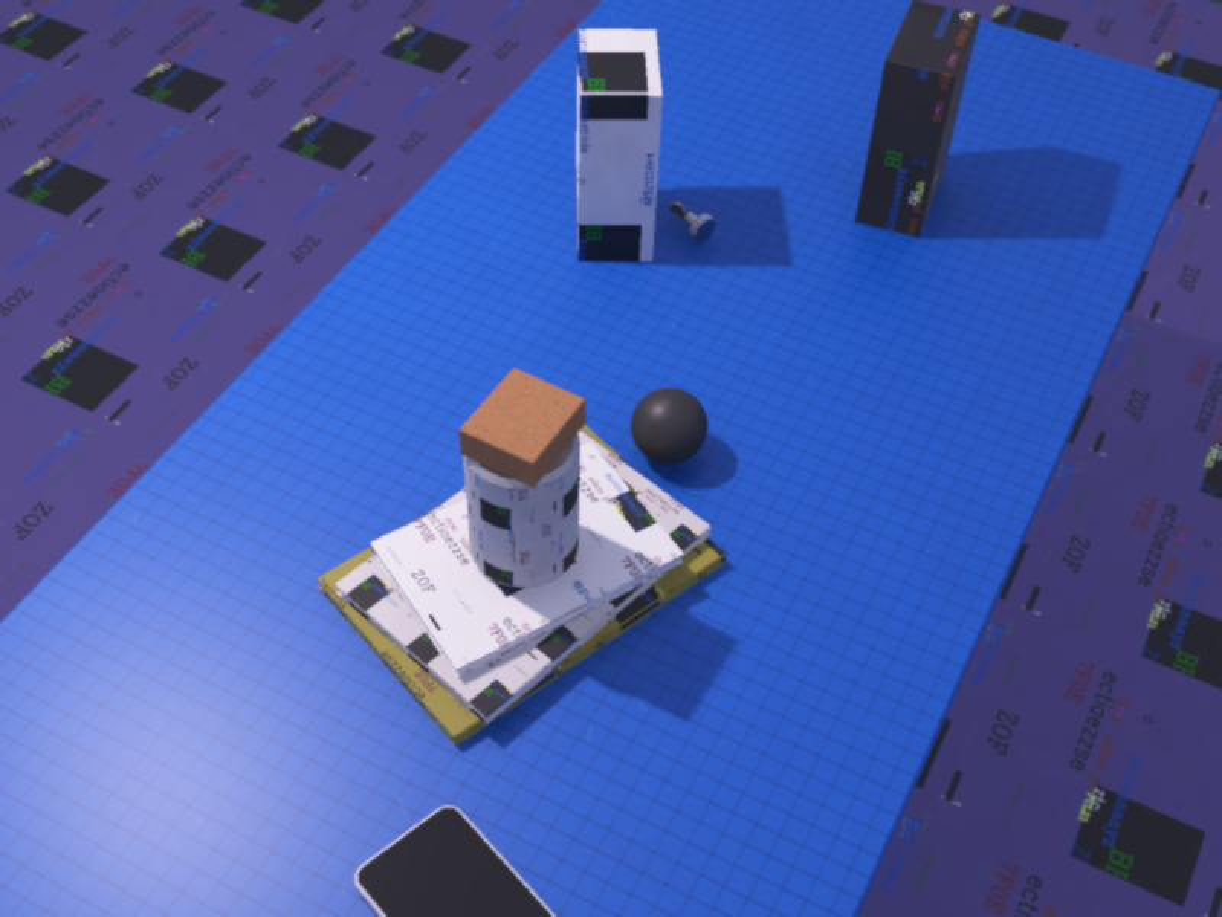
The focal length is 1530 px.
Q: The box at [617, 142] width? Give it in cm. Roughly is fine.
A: 6 centimetres
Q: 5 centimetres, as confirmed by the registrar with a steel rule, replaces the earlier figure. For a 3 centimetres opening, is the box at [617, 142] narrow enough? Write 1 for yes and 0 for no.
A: 0
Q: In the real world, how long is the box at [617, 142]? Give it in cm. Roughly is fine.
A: 15 centimetres
